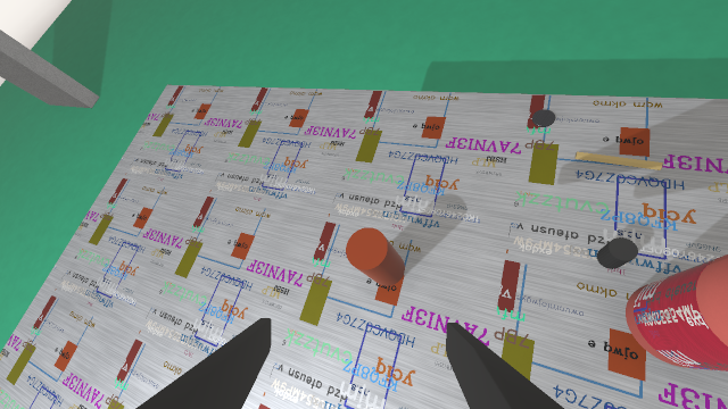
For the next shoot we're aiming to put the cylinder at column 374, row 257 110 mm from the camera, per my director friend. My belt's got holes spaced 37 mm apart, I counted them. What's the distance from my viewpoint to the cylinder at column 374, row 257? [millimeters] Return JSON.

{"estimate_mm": 254}

